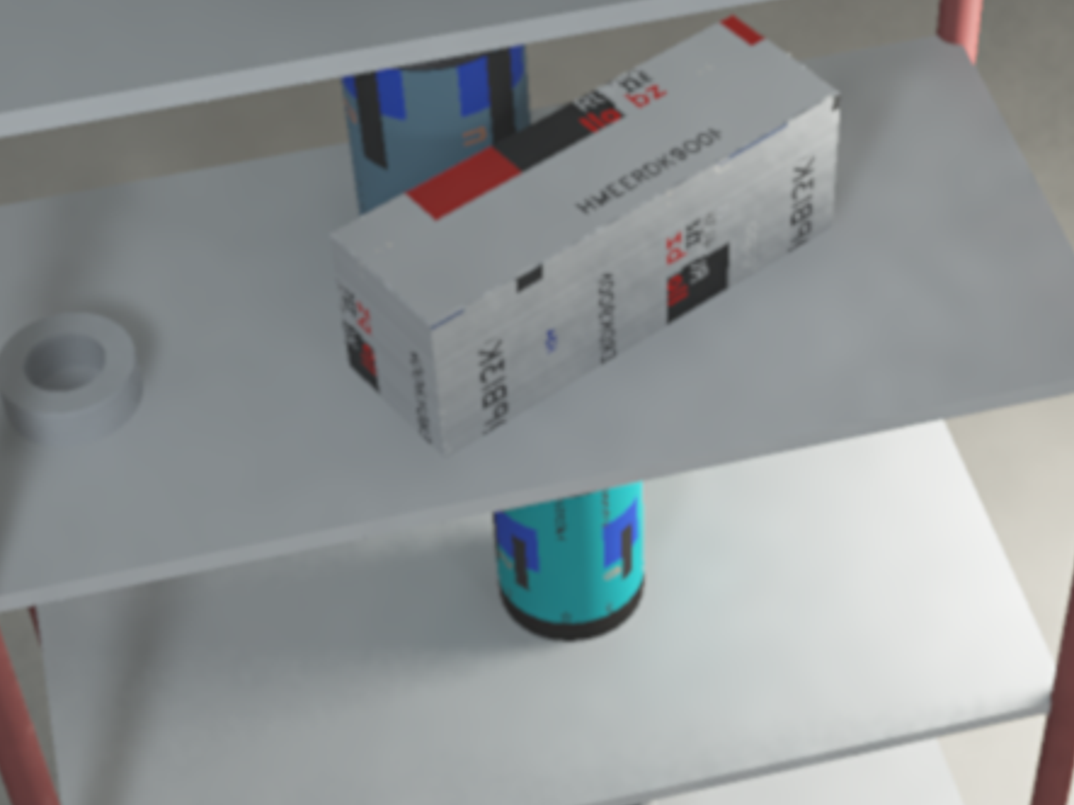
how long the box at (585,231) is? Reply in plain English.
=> My estimate is 8.5 inches.
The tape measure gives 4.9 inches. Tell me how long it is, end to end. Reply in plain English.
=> That's given as 4.9 inches.
